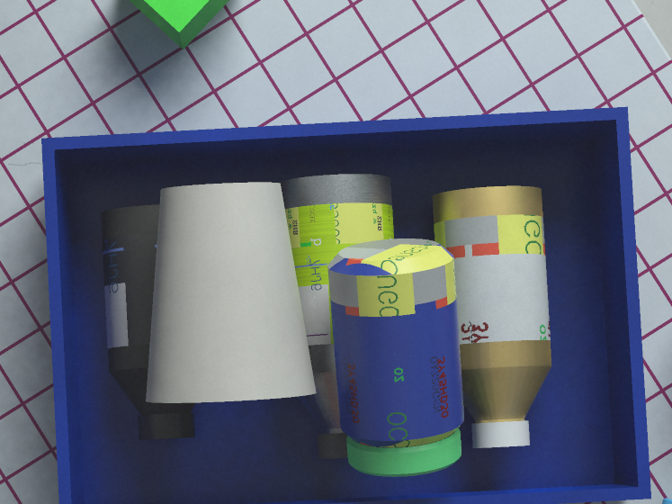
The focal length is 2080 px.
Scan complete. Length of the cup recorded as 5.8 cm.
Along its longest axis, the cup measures 5.8 cm.
